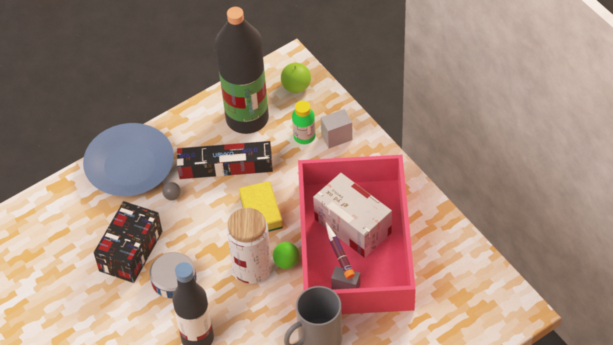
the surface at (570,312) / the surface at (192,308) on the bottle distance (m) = 1.14
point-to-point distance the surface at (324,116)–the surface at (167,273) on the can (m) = 0.45
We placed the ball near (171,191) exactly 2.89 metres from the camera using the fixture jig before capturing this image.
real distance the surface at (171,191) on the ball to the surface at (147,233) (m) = 0.13
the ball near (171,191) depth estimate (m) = 2.89
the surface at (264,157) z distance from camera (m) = 2.92
